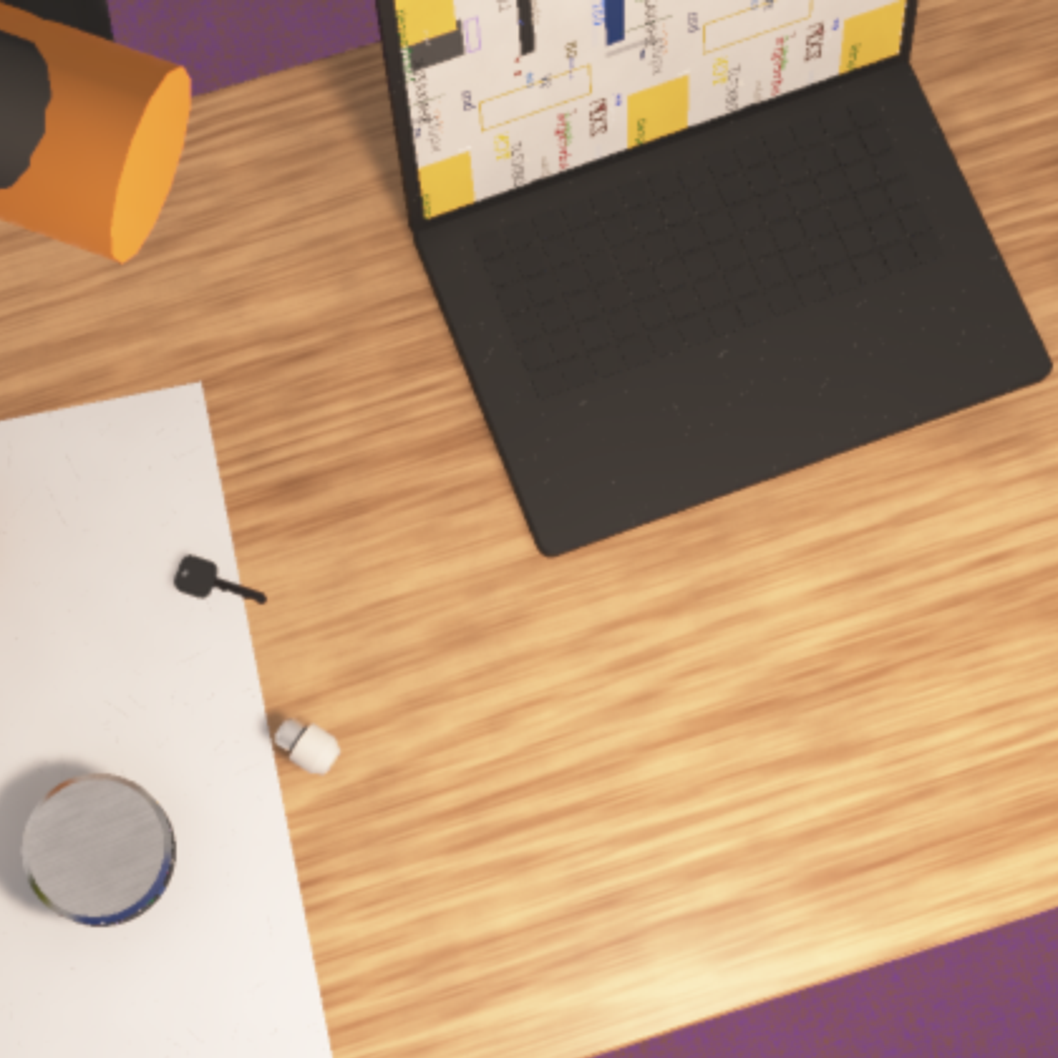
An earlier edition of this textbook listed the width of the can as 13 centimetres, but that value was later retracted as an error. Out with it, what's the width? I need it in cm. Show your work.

Depth ~ 108.2 cm
Endpoints: (23, 850), (175, 850)
Size in pixels = 175 - 23 = 152 px
Focal length ~ 1930 px
True size = depth * size in pixels / focal length = 108.2 * 152 / 1930 = 8.5 cm
